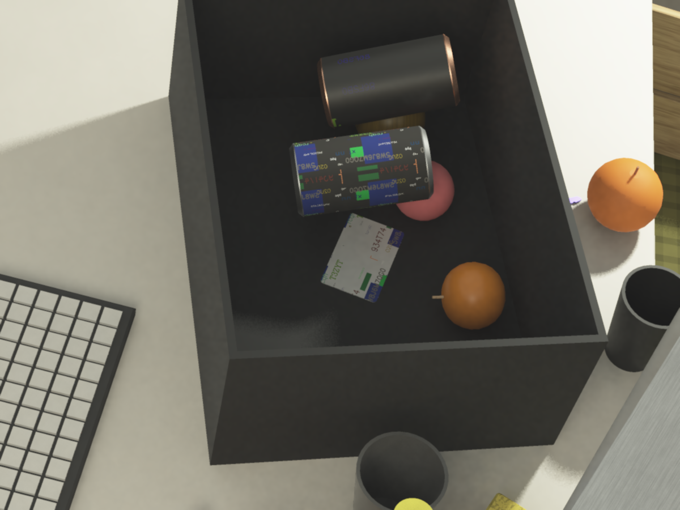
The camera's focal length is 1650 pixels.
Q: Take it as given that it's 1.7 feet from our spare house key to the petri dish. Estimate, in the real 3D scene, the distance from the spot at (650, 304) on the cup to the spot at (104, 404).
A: 1.6 feet
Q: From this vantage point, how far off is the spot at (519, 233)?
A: 4.9 feet
